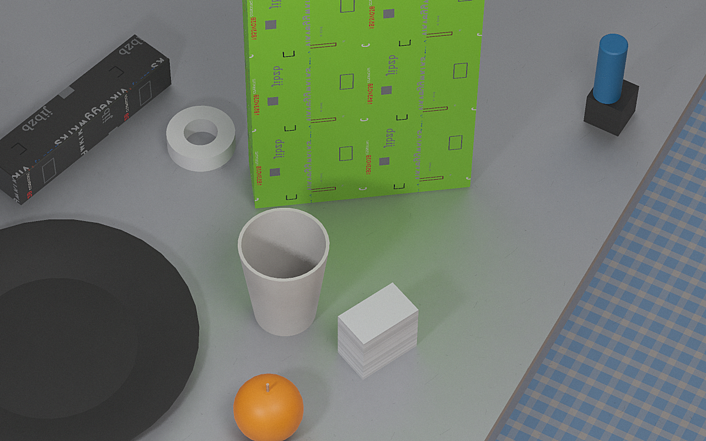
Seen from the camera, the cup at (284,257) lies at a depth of 214 centimetres.
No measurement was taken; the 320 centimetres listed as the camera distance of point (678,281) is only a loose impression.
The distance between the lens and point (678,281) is 296 centimetres.
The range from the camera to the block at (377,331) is 208 centimetres.
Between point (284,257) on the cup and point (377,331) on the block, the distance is 12 centimetres.
